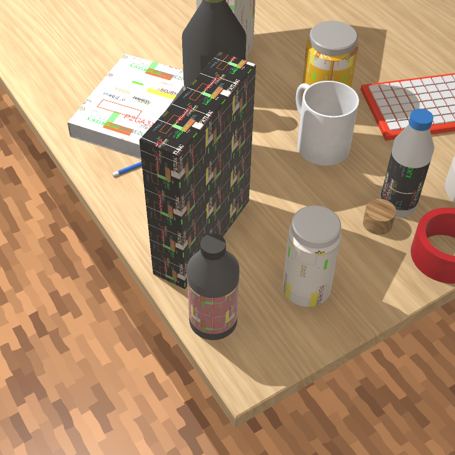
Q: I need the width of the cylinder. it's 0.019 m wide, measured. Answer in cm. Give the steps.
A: Physical span = 1.9 cm, as given
So the width is 1.9 cm.
